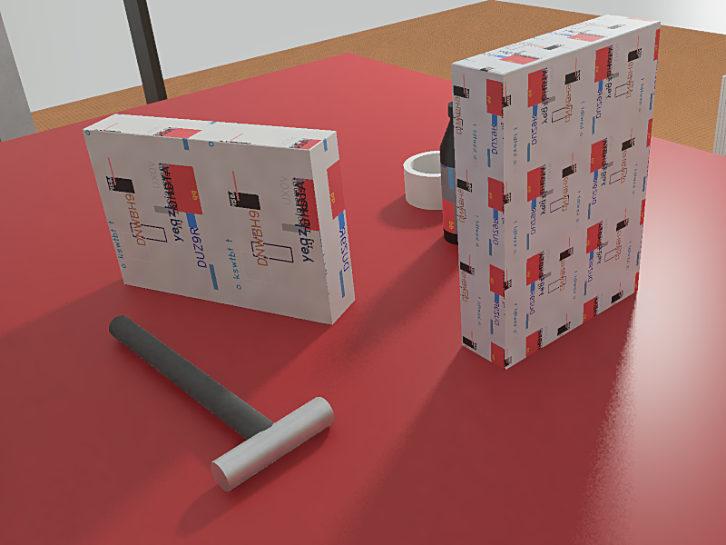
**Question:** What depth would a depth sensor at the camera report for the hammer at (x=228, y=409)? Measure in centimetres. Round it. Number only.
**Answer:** 70

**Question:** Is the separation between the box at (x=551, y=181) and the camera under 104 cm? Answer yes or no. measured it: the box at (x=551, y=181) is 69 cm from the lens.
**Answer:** yes

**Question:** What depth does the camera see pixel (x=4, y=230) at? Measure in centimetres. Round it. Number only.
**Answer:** 114

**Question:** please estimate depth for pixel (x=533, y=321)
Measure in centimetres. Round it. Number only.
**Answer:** 74

